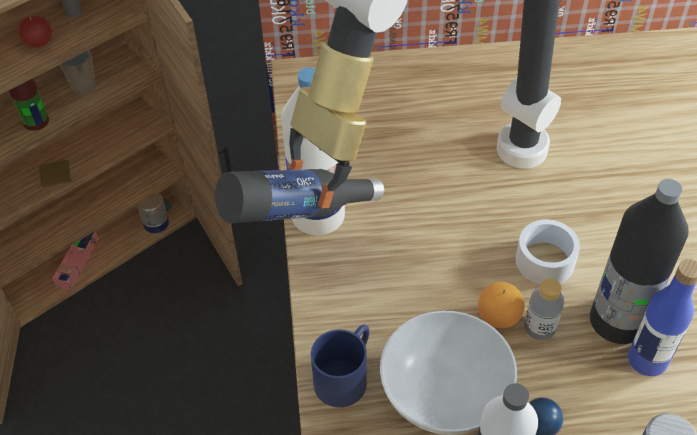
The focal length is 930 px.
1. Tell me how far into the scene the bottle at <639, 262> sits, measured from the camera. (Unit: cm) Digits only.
123
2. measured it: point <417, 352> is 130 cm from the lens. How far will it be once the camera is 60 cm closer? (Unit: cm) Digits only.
70
